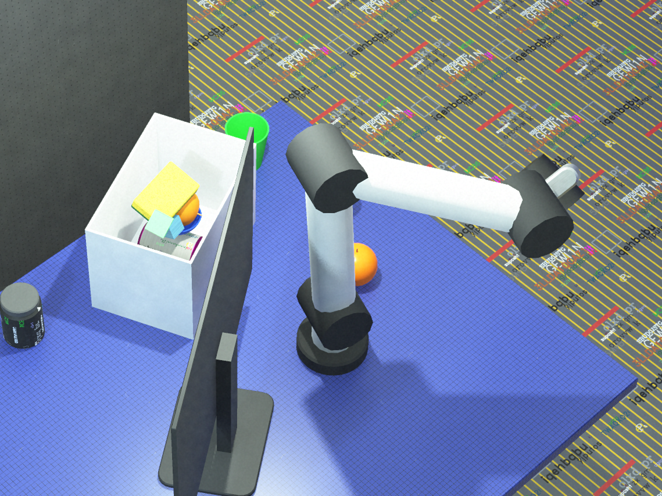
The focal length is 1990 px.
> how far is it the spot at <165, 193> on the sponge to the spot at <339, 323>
roughly 1.3 feet
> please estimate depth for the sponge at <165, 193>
roughly 11.7 feet
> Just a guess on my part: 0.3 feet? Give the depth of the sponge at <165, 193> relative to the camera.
roughly 11.7 feet
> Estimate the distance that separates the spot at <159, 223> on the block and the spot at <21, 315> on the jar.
roughly 1 foot
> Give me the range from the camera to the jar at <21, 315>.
roughly 11.4 feet
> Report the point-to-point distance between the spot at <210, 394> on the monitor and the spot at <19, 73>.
roughly 2.9 feet
